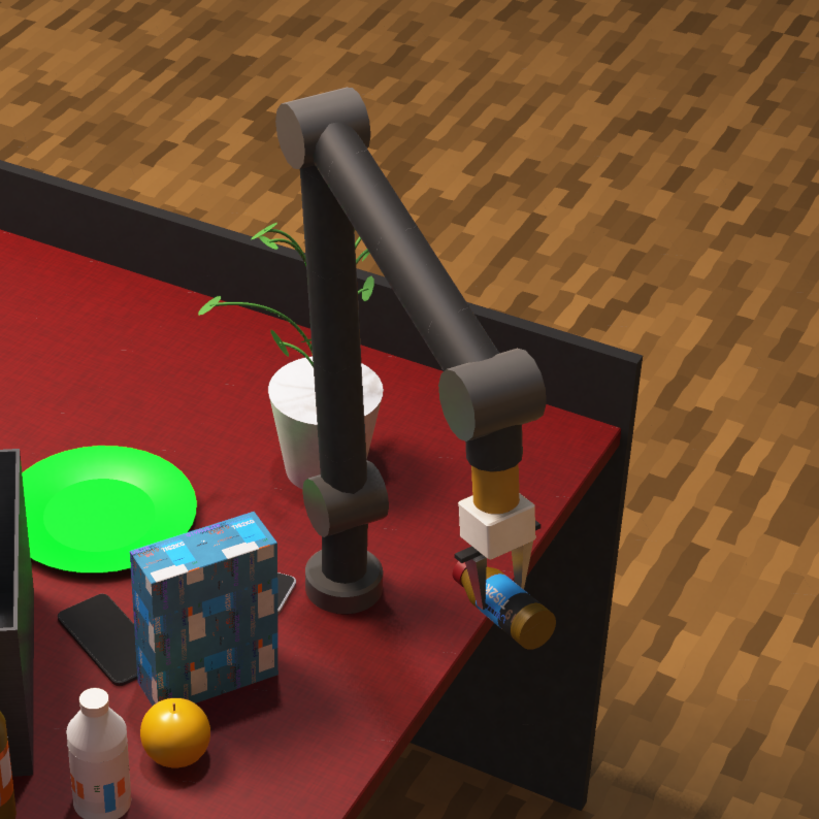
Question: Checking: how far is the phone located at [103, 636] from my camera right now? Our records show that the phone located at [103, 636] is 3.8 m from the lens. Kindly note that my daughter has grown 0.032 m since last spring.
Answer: 3.8 m

